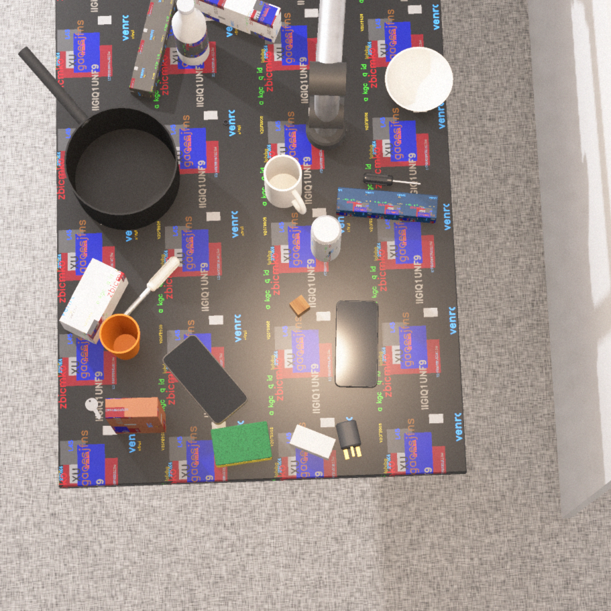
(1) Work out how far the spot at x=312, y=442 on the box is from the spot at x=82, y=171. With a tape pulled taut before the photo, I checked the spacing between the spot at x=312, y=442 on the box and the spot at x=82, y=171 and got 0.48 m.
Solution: No need to estimate: it's 0.48 m.
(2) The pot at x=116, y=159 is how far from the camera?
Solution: It's 2.49 m away.
